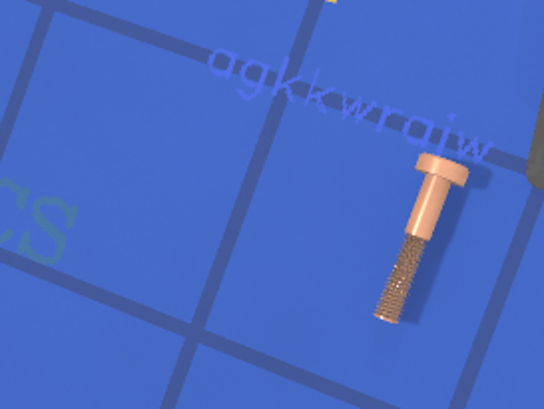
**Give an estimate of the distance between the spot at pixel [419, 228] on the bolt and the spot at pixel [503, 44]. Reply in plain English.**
Just about 3.8 cm.

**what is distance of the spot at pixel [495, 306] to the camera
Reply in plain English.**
Estimated at 18.8 cm.

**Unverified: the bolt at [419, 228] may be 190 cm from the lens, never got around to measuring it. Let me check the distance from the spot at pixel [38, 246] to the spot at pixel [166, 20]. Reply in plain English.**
It comes to 5.2 cm.

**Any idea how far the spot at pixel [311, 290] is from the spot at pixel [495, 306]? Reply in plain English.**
The distance is about 3.4 cm.

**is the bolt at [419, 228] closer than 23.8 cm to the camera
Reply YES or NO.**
YES

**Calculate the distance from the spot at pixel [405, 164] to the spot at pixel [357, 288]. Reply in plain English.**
approx 2.5 cm

